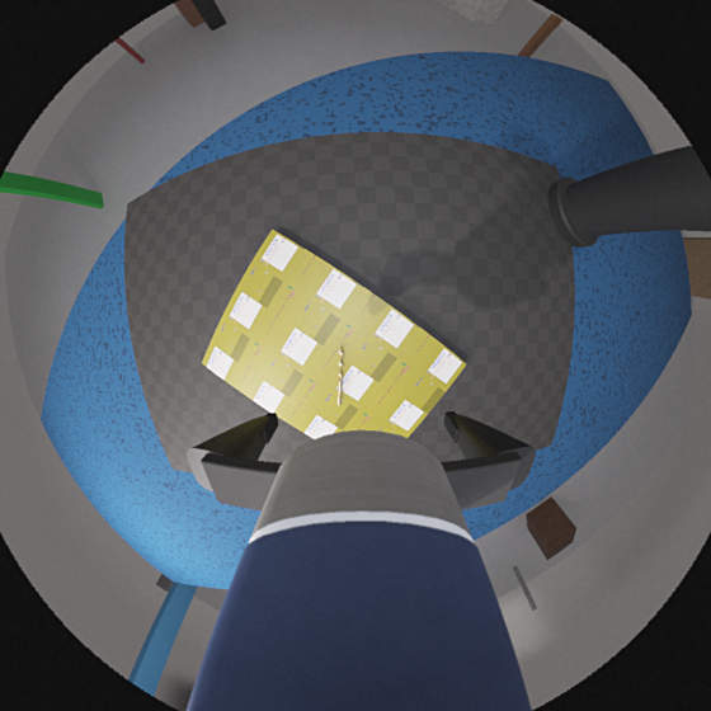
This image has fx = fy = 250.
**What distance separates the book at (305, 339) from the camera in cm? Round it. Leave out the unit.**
22

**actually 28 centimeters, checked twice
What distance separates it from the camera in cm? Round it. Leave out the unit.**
28

